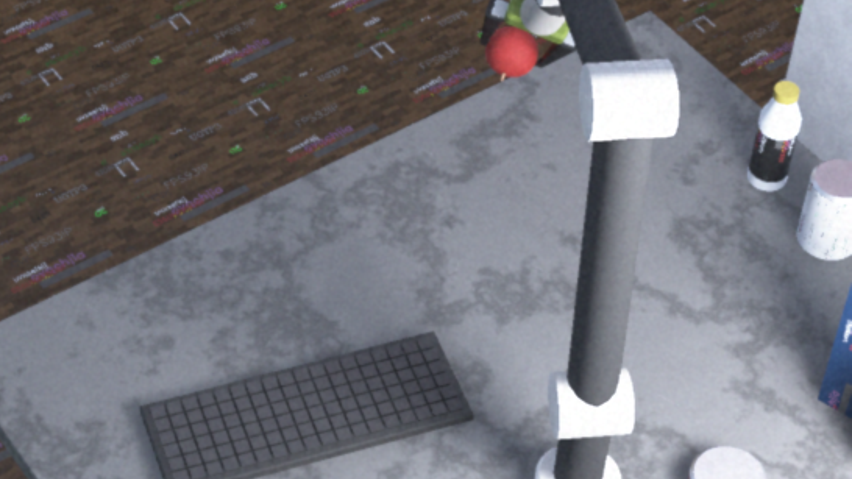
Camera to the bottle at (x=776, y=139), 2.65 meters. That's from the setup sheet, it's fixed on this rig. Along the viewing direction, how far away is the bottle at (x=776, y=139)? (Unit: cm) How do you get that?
Depth: about 265.0 cm (from the question)
No estimate is needed, so the answer is 265.0 cm.
